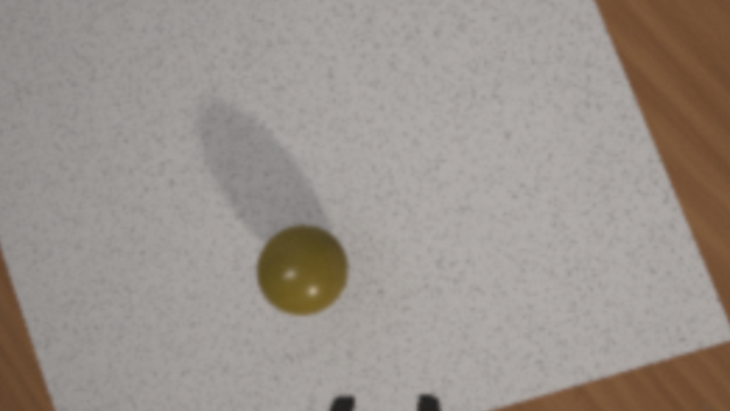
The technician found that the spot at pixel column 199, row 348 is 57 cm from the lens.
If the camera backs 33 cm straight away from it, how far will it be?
90 cm.
